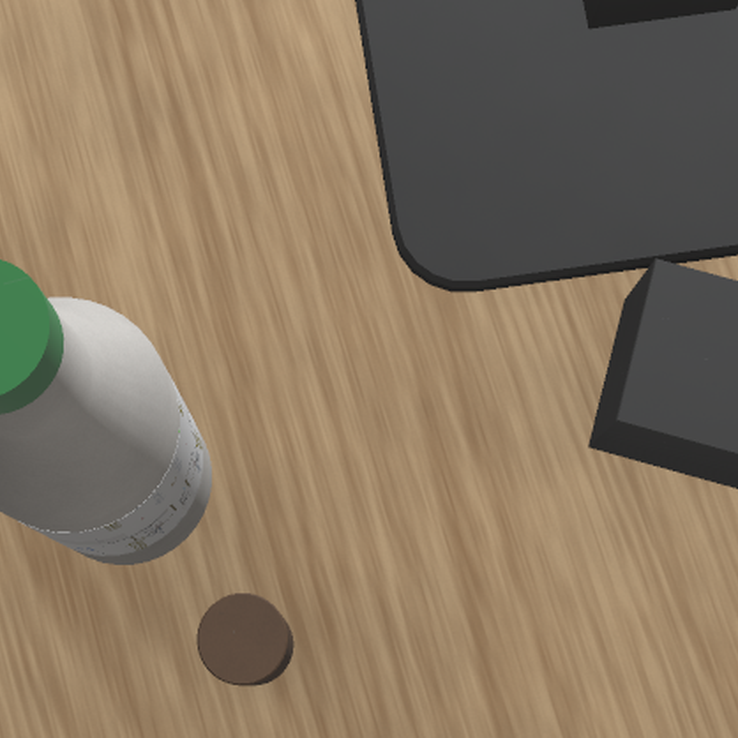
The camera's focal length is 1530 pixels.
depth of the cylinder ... 17.8 in.
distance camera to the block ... 19.1 in.
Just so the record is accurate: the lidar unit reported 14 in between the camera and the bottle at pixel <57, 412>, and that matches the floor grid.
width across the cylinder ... 1.1 in.
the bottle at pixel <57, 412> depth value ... 14 in.
